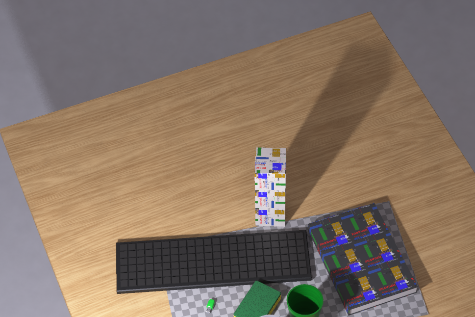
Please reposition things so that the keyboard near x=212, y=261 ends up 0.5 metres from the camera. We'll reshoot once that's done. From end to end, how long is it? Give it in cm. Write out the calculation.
Distance ~ 281.1 cm
Endpoints: (116, 268), (309, 254)
Apparent size = sqrt((309 - 116)**2 + (268 - 254)**2) = 194 px
Focal length ~ 1250 px
Real size = distance * apparent size / focal length = 281.1 * 194 / 1250 = 43.6 cm
